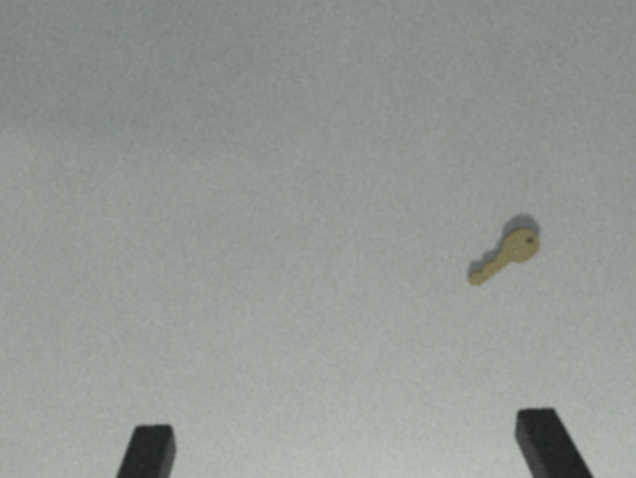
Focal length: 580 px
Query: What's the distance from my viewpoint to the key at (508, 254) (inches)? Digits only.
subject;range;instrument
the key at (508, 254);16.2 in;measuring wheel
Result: 16.2
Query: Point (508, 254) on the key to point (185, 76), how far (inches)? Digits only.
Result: 9.9
